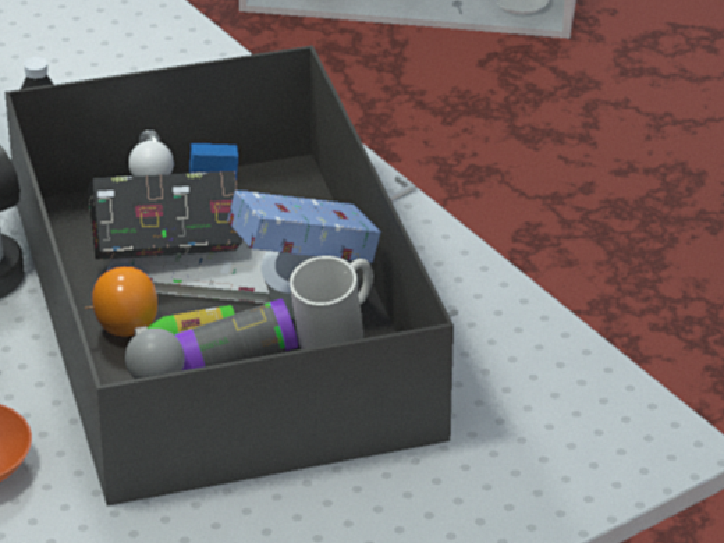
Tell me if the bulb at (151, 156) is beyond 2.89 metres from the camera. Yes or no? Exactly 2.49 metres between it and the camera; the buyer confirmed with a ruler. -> no
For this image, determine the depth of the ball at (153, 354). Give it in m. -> 2.26
